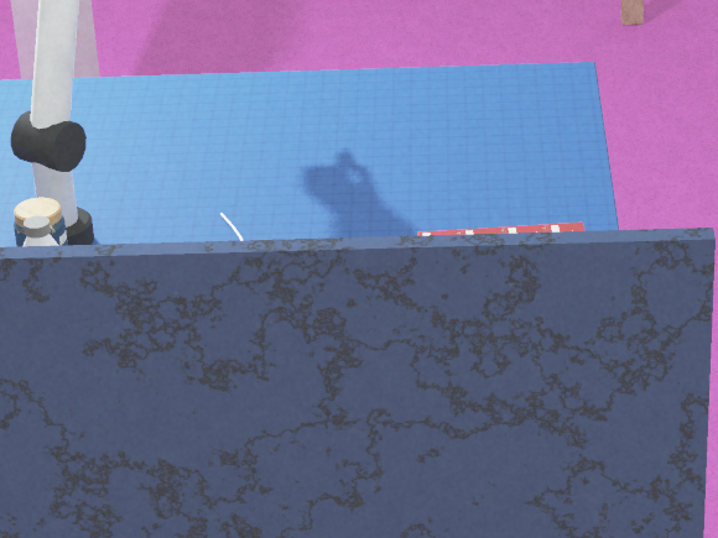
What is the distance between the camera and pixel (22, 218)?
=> 2.84 metres
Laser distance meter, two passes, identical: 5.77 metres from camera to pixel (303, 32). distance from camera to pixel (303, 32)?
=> 5.77 metres
